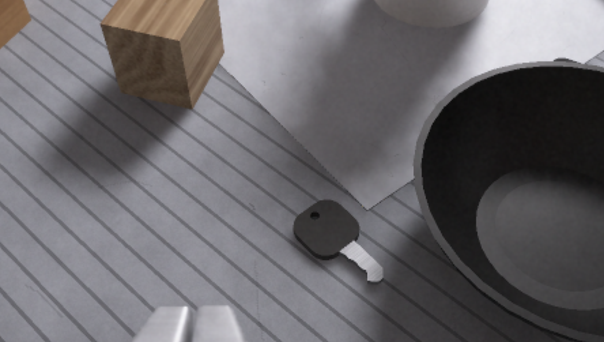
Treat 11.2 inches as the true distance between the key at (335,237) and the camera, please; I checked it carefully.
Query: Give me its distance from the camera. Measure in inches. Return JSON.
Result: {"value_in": 11.2}
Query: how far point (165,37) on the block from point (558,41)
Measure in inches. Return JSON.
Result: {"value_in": 8.1}
